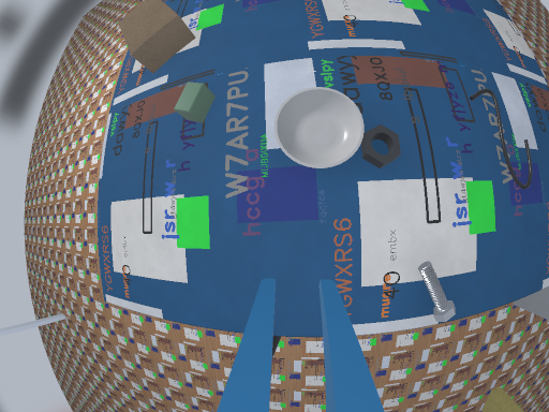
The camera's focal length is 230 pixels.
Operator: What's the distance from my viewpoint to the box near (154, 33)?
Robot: That's 0.244 m.
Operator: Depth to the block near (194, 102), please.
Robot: Roughly 0.242 m from the viewpoint.
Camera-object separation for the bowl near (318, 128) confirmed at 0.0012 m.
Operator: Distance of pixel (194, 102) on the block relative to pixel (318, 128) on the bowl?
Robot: Somewhere around 0.151 m.
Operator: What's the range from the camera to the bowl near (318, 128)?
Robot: That 0.0012 m doesn't fit this picture. I'd estimate 0.241 m.
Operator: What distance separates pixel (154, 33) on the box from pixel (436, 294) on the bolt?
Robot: ~0.511 m
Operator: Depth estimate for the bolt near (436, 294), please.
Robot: The depth is 0.186 m.
